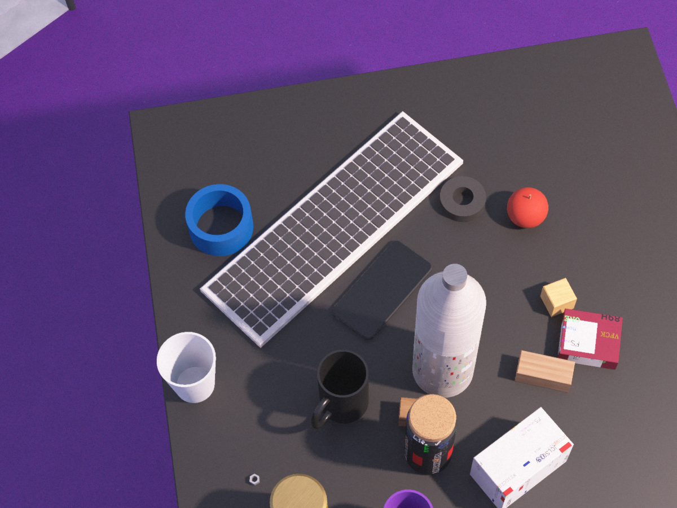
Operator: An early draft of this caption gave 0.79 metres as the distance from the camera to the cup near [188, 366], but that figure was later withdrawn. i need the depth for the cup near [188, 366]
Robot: 1.85 metres from the camera.
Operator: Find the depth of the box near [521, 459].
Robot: I'd say 1.71 metres.
